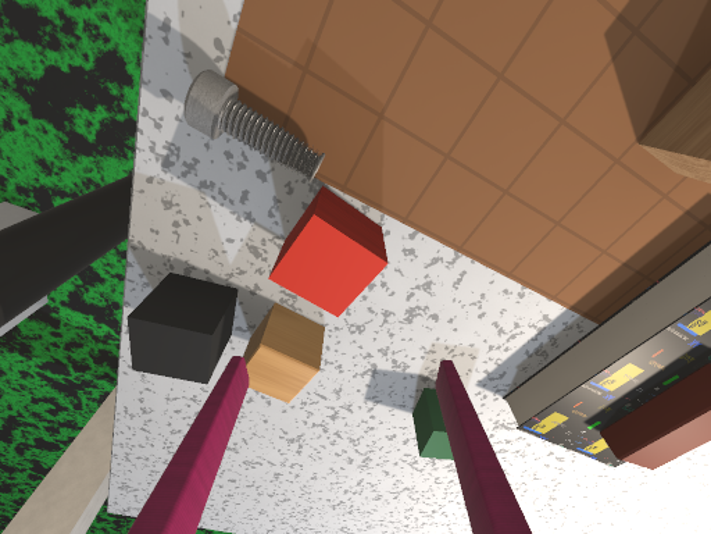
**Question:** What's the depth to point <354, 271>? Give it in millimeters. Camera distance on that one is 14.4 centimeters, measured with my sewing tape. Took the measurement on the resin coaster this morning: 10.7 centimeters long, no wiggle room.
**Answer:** 144

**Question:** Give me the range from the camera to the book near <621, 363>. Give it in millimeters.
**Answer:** 197

